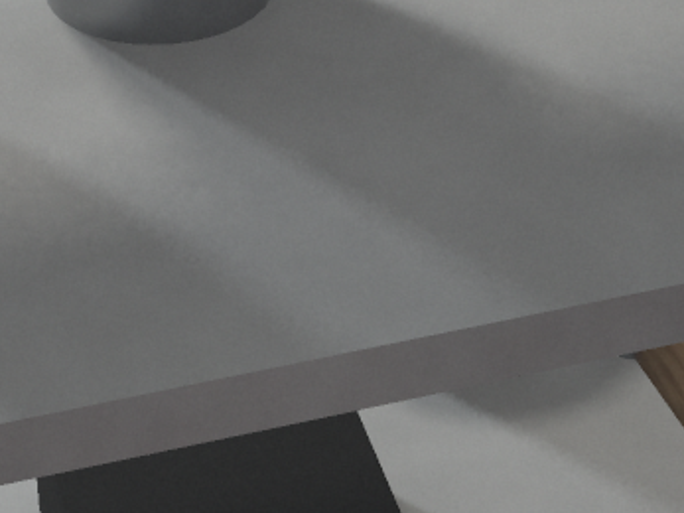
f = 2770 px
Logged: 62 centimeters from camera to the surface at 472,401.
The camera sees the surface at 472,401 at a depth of 62 centimeters.
